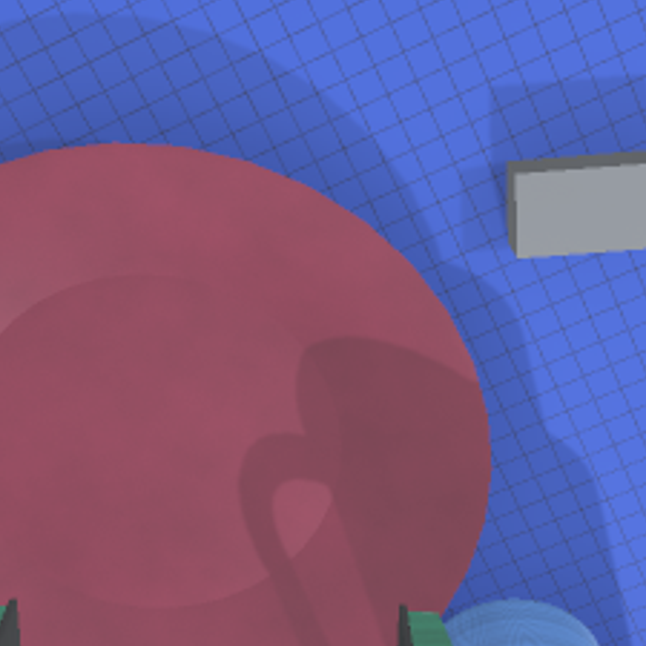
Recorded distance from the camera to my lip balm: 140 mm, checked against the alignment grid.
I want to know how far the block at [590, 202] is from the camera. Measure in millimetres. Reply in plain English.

Somewhere near 317 mm.

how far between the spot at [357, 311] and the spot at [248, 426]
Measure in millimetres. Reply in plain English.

Around 63 mm.

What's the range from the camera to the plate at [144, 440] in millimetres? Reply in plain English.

The depth is 364 mm.

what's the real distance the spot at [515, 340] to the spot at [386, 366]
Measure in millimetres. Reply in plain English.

Approximately 49 mm.

